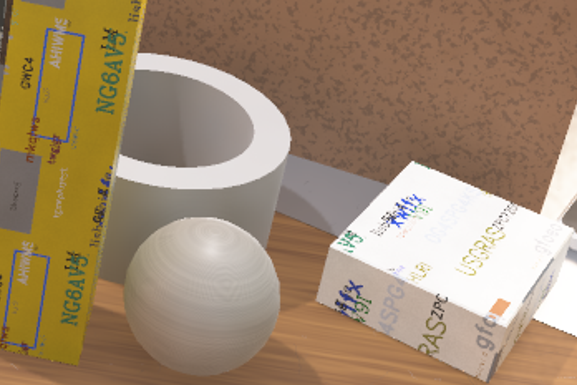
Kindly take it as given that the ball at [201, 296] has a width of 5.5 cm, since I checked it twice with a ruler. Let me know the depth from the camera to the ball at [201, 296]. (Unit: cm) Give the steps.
True size ≈ 5.5 cm (from the question)
Opposite edges: (123, 296), (279, 296)
Apparent size = 279 − 123 = 156 px
Focal length ≈ 1560 px
Depth = focal length × true size ÷ apparent size = 1560 × 5.5 ÷ 156 = 55.0 cm
